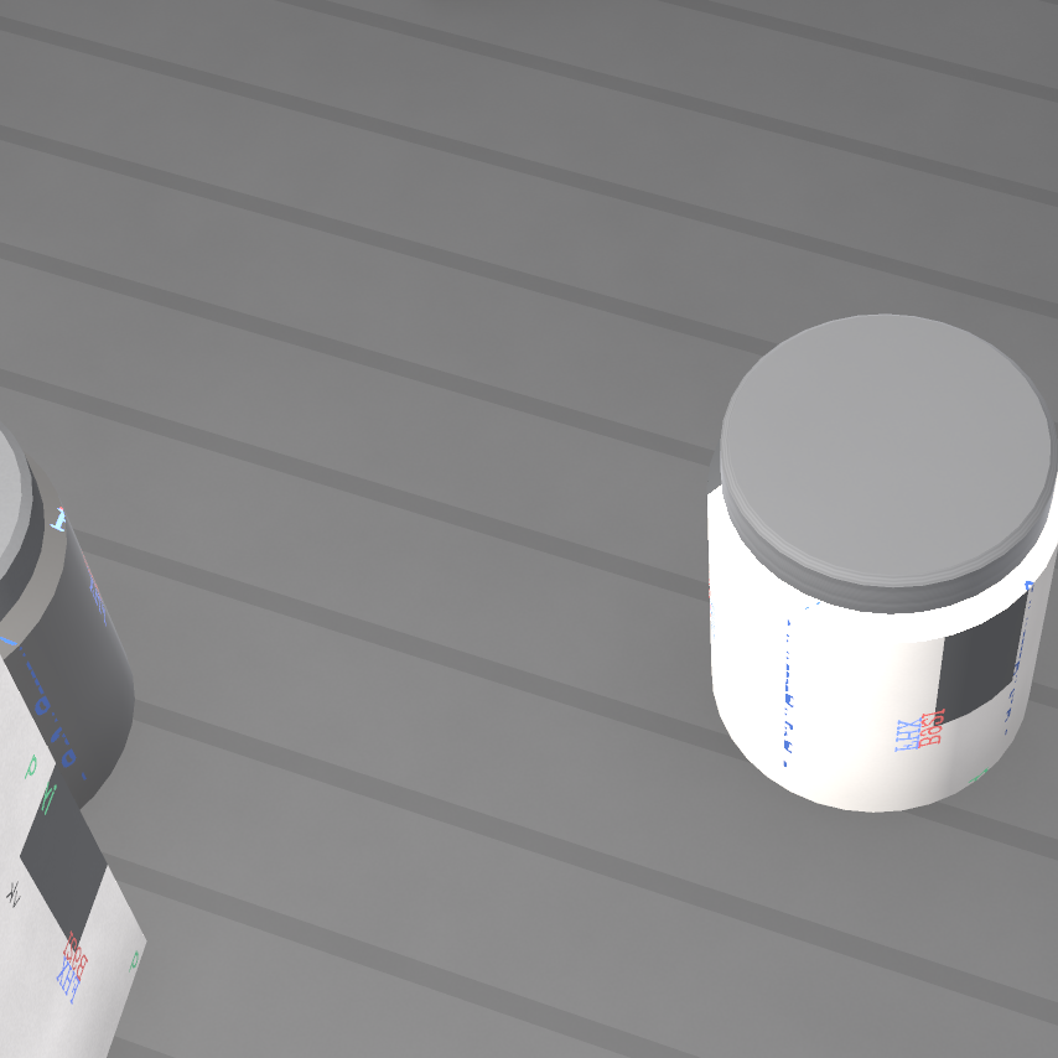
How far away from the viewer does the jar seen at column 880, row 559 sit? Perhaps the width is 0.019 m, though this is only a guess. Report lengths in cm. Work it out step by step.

Physical size ≈ 8.0 cm
Opposite edges: (708, 567), (1054, 558)
Size in pixels = sqrt((1054 - 708)^2 + (567 - 558)^2) = 346 px
Focal length ≈ 2340 px
Distance = focal length * physical size / size in pixels = 2340 * 8.0 / 346 = 54.1 cm
